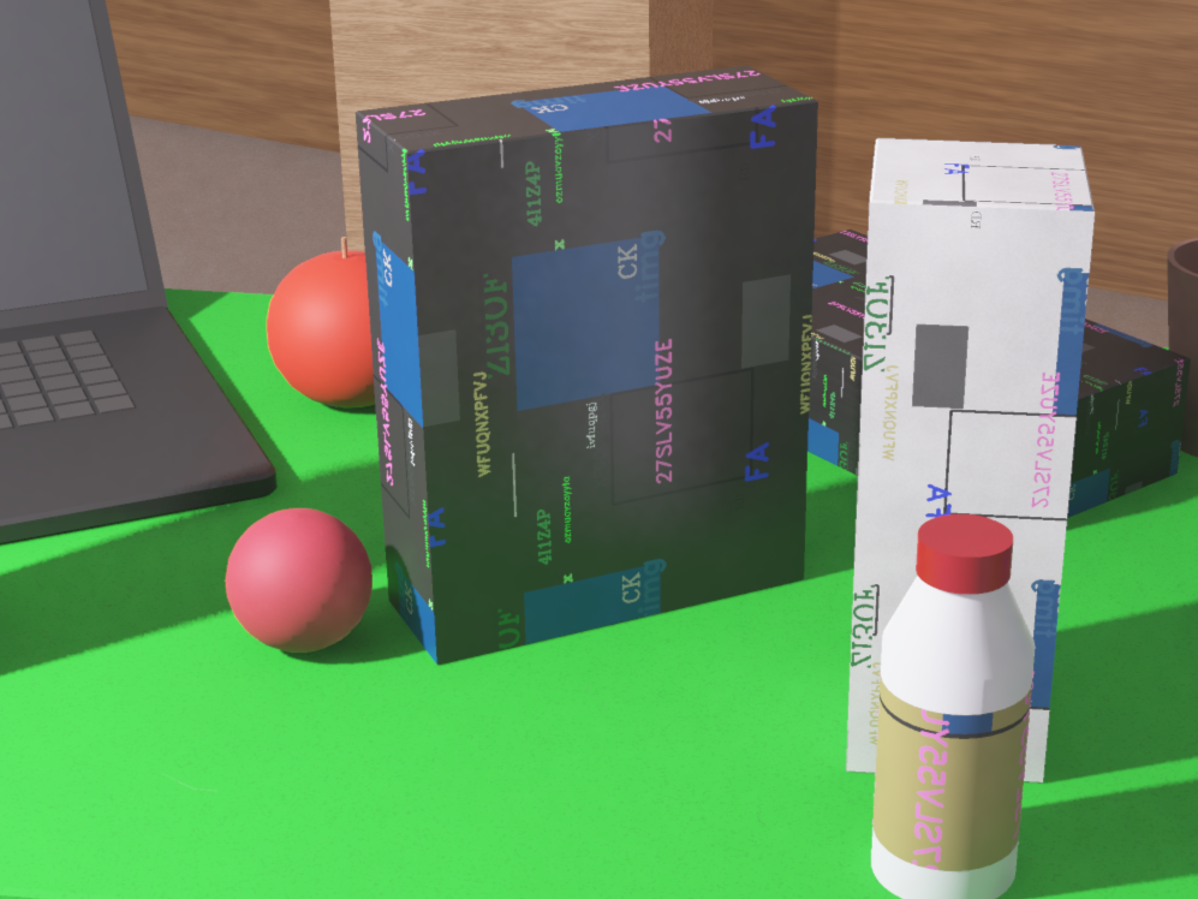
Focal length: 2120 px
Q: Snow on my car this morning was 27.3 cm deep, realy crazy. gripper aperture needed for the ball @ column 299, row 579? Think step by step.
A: Distance ≈ 82.0 cm
Opposite edges: (226, 580), (371, 580)
Span in the image = 371 - 226 = 145 px
Real span = distance · span in the image / focal length = 82.0 · 145 / 2120 = 5.6 cm
